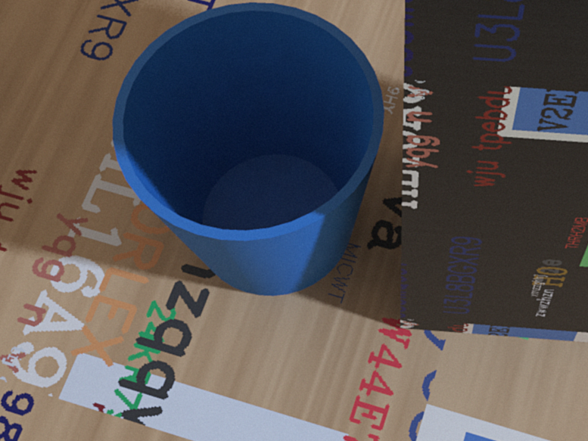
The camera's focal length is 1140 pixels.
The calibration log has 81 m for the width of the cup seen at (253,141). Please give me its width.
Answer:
It looks closer to 81 millimetres, so I'd double-check that 81 m.
